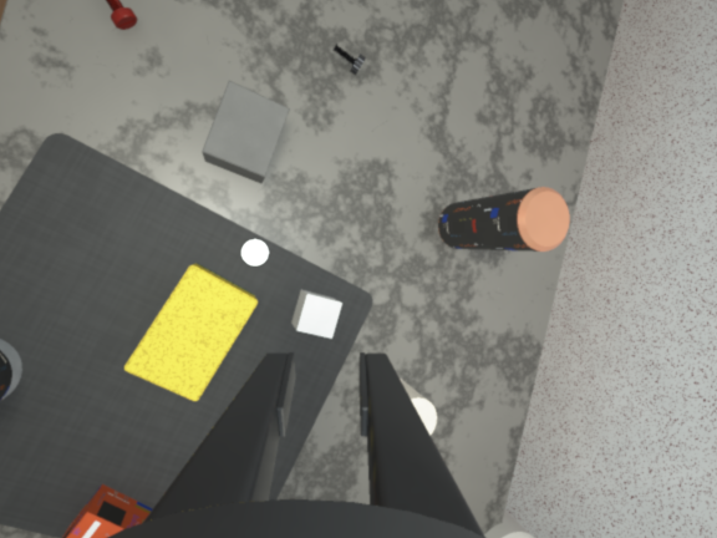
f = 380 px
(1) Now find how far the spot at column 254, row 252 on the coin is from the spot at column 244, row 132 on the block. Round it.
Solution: I'd say 11 centimeters.
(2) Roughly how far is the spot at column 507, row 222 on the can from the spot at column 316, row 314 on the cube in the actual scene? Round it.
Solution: Around 19 centimeters.
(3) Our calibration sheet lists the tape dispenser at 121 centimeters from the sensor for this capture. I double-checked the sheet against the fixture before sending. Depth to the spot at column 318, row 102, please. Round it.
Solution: The spot at column 318, row 102 sits about 38 centimeters away.
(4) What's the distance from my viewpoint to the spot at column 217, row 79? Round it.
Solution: It's about 35 centimeters away.
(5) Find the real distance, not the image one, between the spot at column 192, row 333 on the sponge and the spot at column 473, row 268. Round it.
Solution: I get 31 centimeters.
